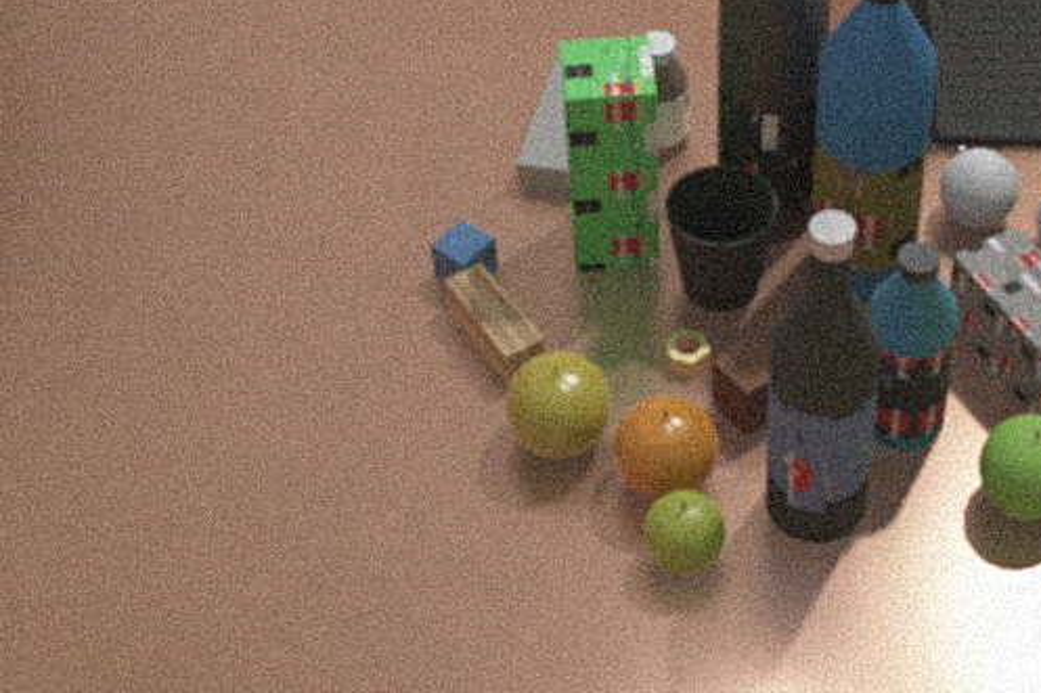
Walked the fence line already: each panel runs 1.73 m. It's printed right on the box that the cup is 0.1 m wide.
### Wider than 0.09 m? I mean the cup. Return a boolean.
True

